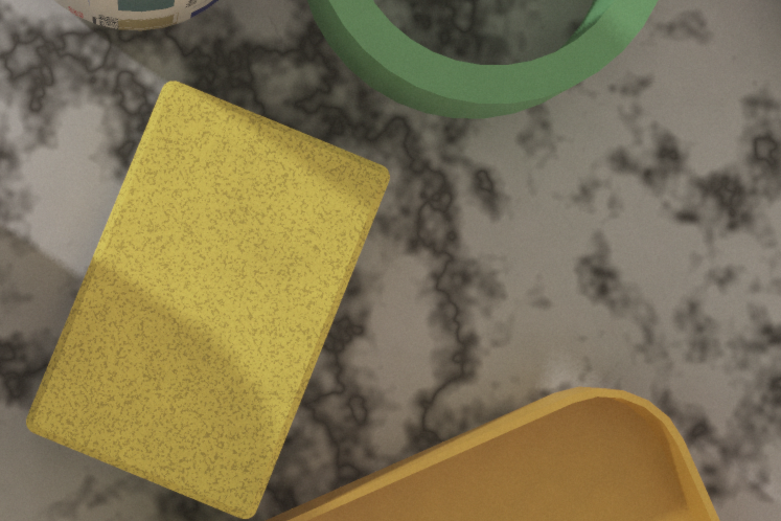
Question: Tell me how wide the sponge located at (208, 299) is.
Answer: ~6.5cm.

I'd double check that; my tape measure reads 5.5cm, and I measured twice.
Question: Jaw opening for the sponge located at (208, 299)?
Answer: 5.5cm.

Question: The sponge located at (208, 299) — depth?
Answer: ~57.8cm.

